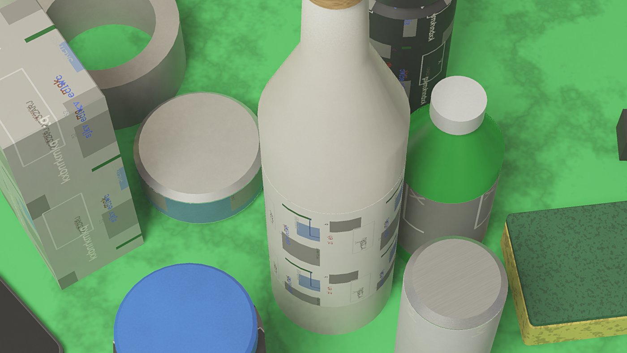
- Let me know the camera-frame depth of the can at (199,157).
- Around 0.767 m.
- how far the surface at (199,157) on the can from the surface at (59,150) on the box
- roughly 0.136 m
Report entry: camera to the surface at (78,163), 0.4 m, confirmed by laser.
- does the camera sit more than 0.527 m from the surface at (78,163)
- No.
